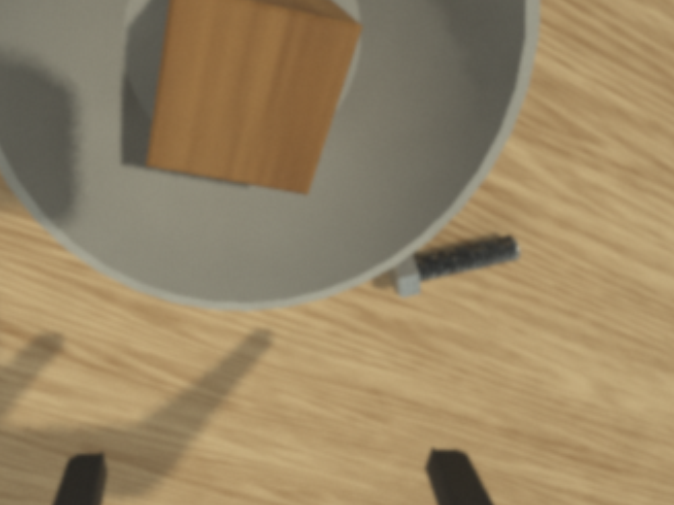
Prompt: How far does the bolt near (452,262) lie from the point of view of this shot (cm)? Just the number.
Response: 20.5

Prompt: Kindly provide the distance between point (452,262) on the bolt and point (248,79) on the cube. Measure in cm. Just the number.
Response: 11.2

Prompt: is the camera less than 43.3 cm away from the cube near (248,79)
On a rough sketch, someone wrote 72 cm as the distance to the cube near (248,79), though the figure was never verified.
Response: yes

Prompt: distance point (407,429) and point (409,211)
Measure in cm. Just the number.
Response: 14.7

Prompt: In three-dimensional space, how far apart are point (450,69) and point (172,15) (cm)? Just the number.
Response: 7.5

